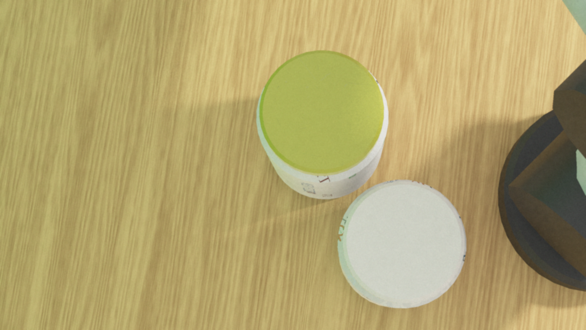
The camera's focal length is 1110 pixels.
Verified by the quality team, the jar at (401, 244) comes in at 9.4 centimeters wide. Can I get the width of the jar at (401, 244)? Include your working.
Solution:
True size ≈ 9.4 cm (your figure)
No estimate is needed, so the answer is 9.4 cm.
